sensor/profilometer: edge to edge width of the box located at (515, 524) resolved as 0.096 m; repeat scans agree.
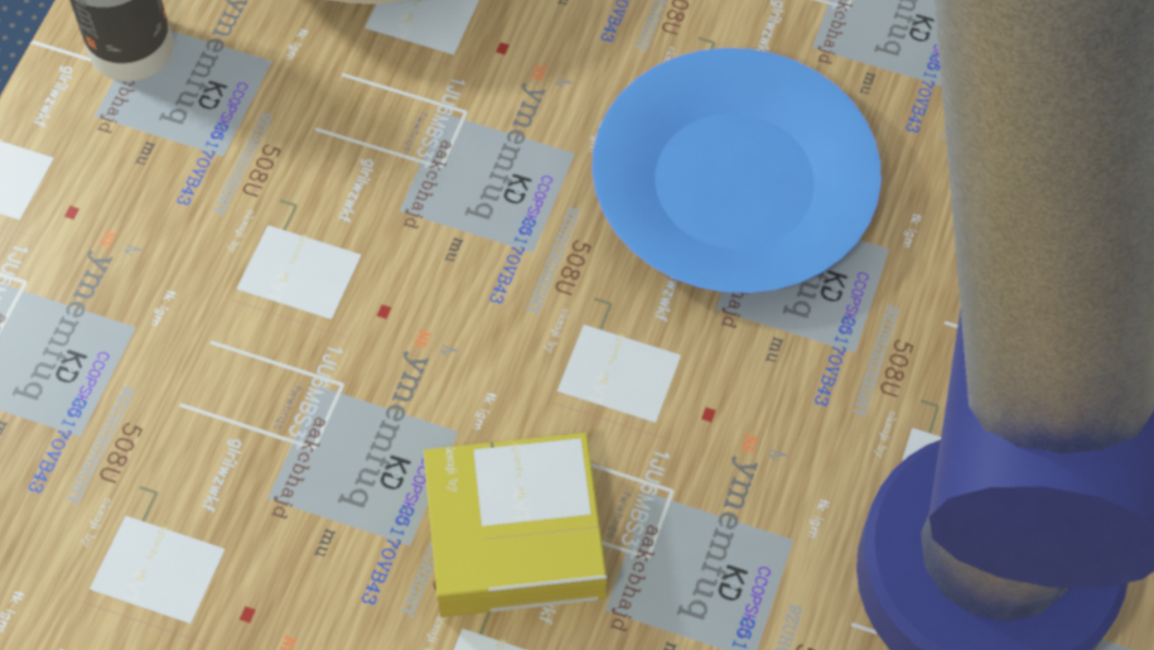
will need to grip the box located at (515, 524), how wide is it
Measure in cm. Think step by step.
Actual size = 9.6 cm (as stated)
So the width is 9.6 cm.
